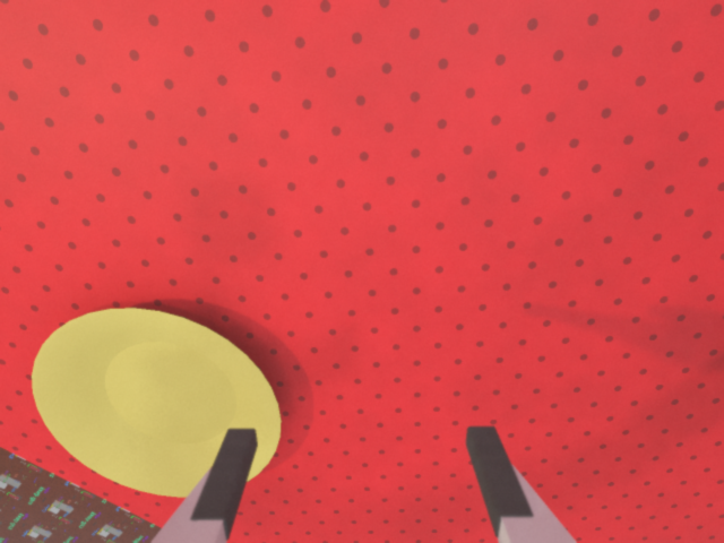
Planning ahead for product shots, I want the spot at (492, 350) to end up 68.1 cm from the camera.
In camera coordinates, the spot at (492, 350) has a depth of 27.2 cm.
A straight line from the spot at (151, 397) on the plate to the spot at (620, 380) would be 34.5 cm long.
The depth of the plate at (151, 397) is 29.3 cm.
